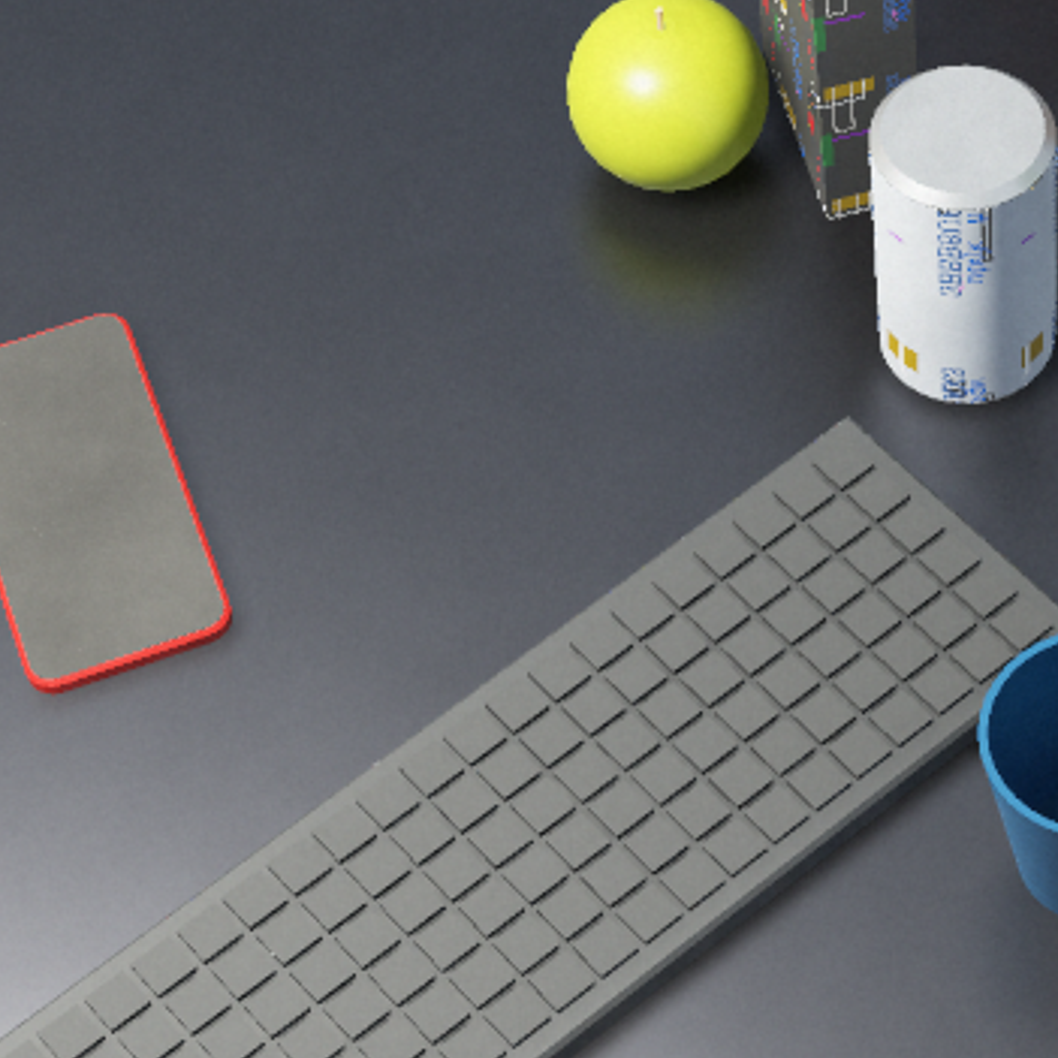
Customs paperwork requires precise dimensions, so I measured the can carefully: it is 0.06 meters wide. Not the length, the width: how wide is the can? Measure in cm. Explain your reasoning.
Real span ≈ 6.0 cm (your figure)
There's nothing to calculate: the width is 6.0 cm.
